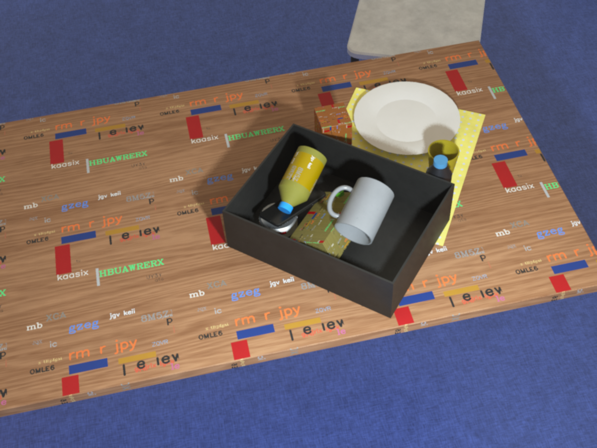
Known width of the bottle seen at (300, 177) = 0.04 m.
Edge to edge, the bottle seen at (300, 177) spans 0.04 m.
